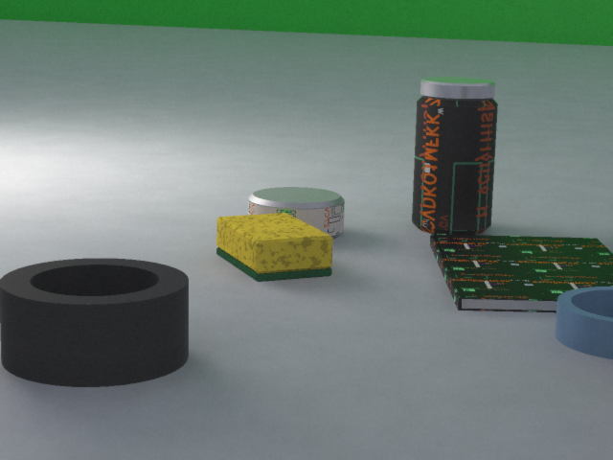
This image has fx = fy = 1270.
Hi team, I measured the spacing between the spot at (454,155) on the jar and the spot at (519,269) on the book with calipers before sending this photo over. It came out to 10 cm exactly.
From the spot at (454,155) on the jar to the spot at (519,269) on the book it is 10 cm.
